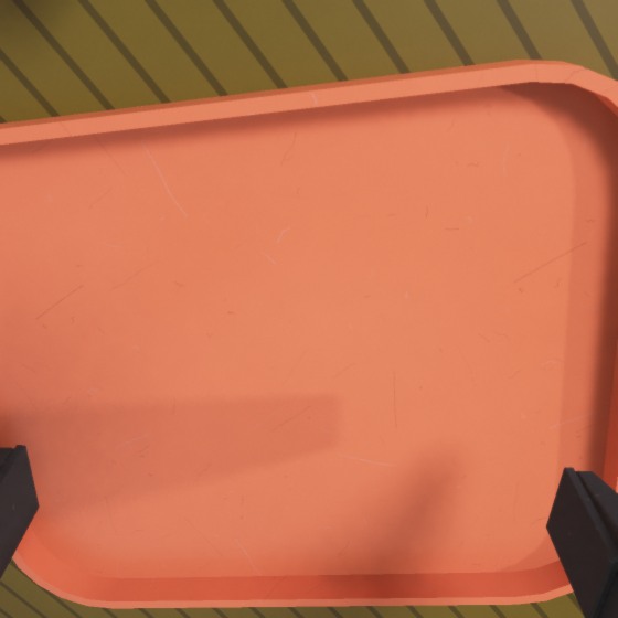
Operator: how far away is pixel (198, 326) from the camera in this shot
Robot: 14.3 centimeters.
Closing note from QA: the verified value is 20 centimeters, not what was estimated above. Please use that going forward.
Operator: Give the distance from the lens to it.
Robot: 20 centimeters.
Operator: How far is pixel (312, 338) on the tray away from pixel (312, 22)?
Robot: 9.3 centimeters.
